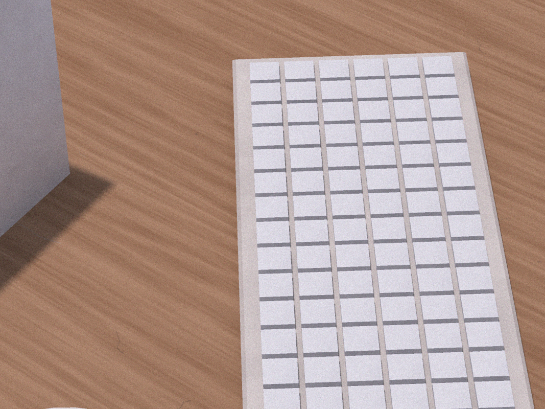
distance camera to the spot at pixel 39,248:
0.935 meters.
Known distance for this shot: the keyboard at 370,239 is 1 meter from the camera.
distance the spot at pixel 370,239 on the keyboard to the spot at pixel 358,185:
0.041 meters.
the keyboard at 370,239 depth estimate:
1 meter.
